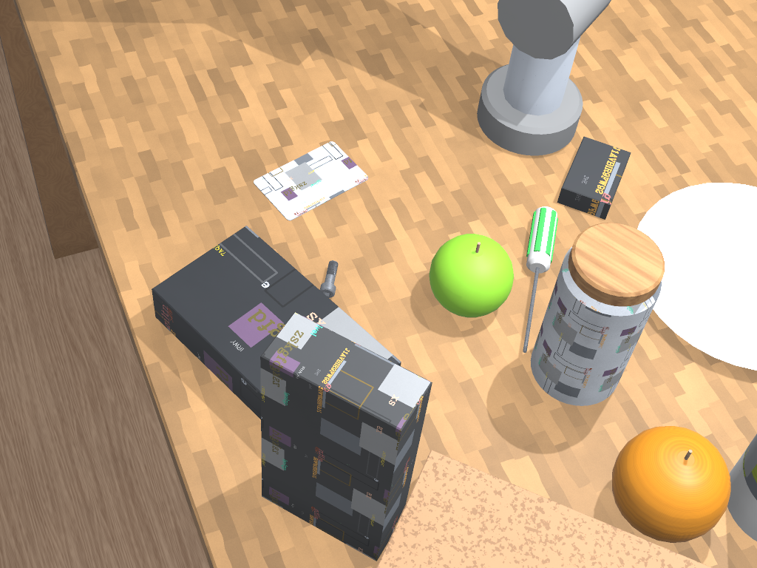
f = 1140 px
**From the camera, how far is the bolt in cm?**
It's 90.6 centimetres away.

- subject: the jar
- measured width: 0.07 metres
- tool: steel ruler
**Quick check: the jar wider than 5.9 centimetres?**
Yep.

